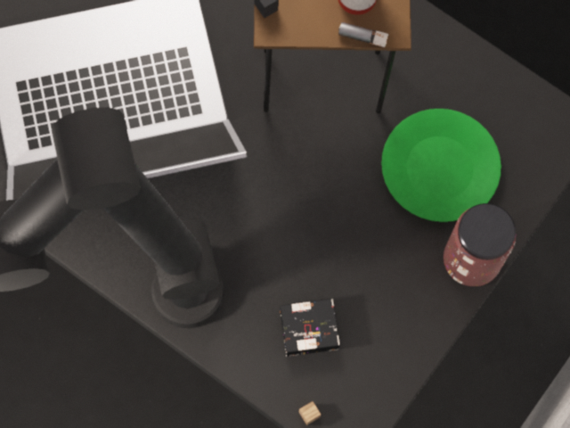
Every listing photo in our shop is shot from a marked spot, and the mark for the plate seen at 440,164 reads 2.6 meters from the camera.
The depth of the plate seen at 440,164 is 2.6 meters.
